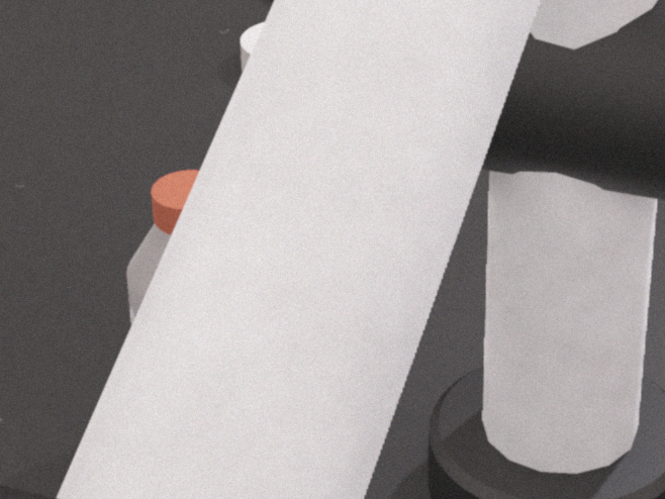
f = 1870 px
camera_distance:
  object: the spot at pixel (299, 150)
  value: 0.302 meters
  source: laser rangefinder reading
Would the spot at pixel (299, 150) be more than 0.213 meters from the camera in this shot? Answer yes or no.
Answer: yes
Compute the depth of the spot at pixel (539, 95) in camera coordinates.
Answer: 0.459 meters.
